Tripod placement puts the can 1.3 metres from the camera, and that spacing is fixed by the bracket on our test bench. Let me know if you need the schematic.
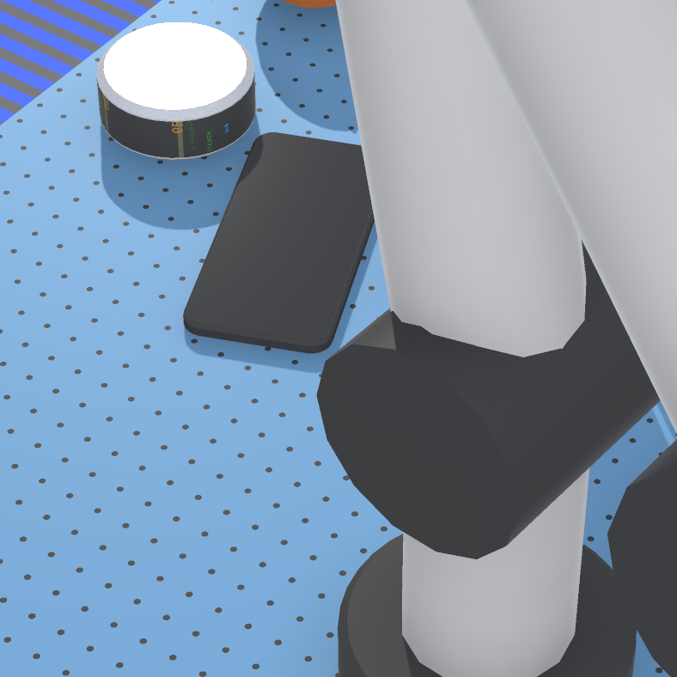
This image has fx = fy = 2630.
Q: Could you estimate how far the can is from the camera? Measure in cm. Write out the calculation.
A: Depth = 130.0 cm (given)
No estimate is needed, so the answer is 130.0 cm.
